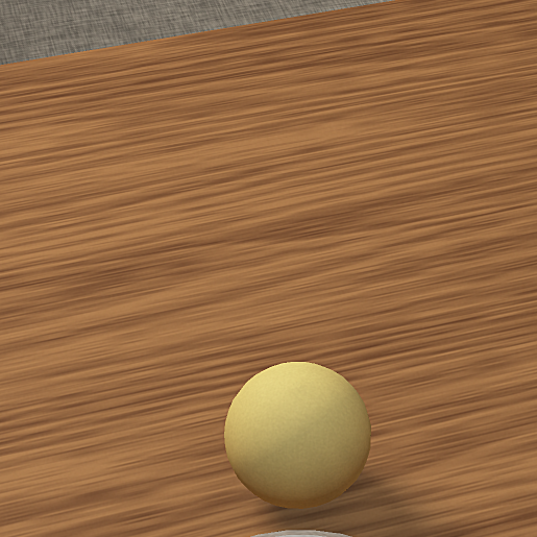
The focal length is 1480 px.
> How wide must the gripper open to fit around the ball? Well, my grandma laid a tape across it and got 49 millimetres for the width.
49 millimetres
